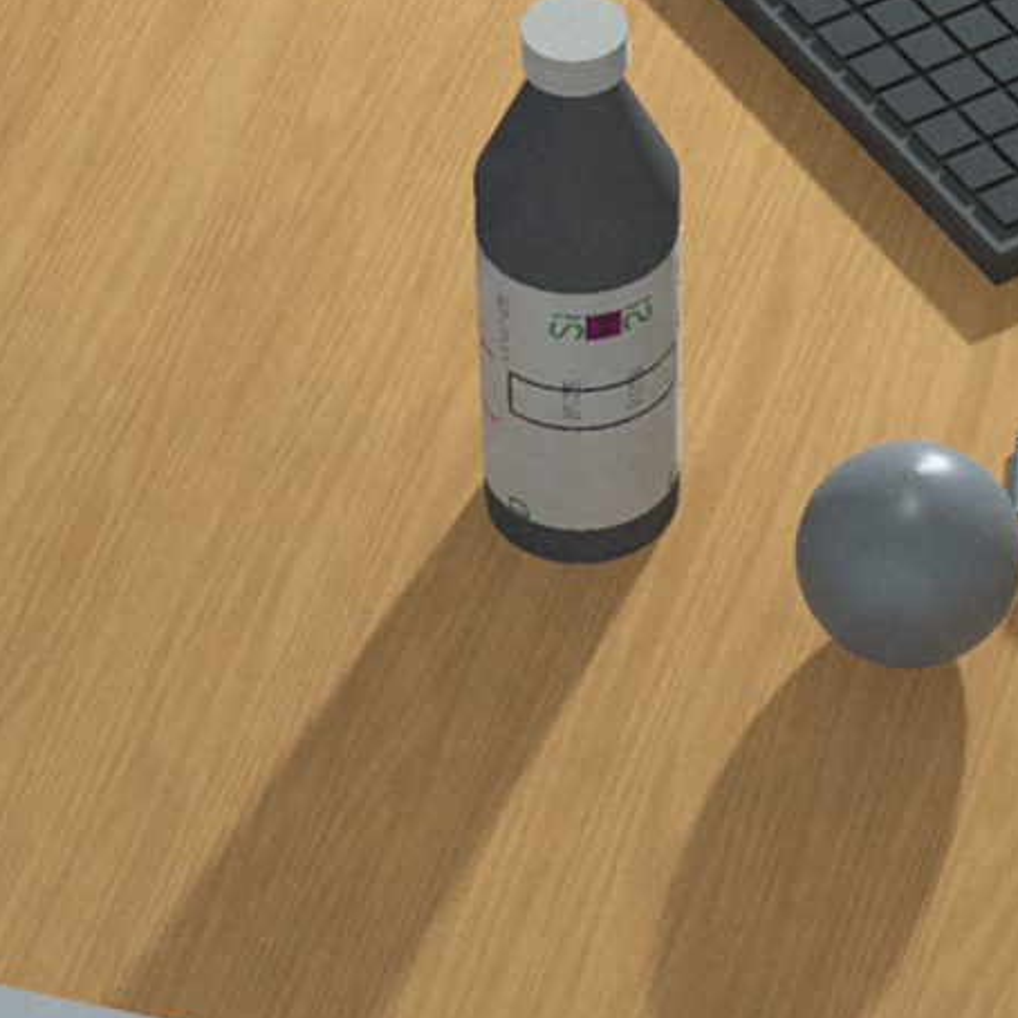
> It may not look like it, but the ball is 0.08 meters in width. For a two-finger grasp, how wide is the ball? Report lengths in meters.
0.08 meters
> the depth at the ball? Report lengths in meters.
1.75 meters
